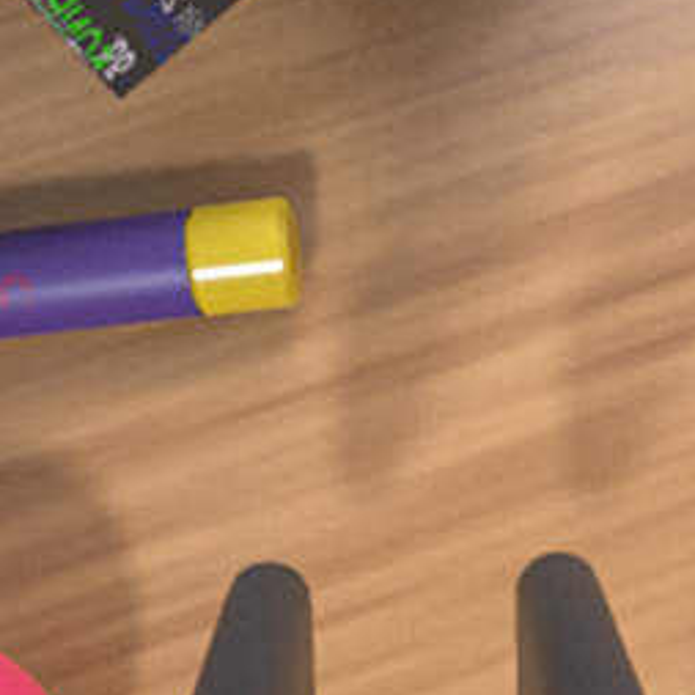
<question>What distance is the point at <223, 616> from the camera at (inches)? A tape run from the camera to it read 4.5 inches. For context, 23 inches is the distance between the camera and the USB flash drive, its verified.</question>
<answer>4.5 inches.</answer>
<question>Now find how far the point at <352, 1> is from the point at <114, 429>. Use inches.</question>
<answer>2.7 inches.</answer>
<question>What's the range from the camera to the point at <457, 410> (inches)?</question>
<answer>6.5 inches.</answer>
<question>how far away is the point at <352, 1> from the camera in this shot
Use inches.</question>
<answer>7.1 inches.</answer>
